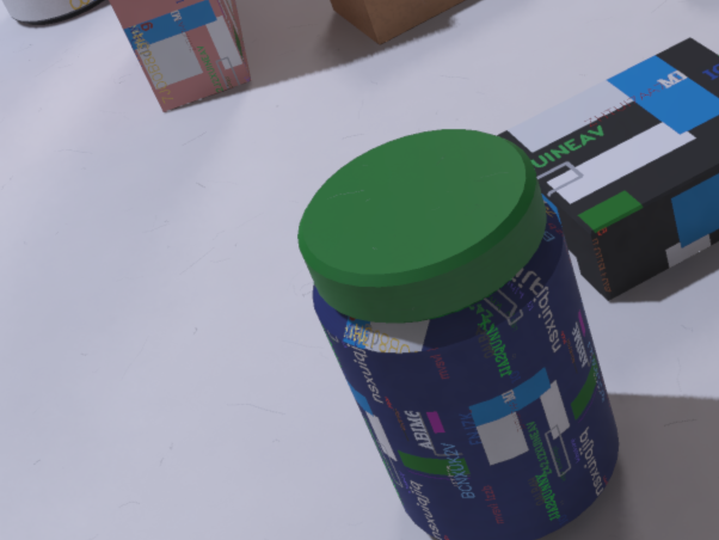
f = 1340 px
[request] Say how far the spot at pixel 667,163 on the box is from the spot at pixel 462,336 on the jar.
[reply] Close to 141 mm.
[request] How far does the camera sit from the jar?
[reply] Maybe 304 mm.
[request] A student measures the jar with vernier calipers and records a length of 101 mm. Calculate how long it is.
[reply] 101 mm.
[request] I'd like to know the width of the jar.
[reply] 57 mm wide.
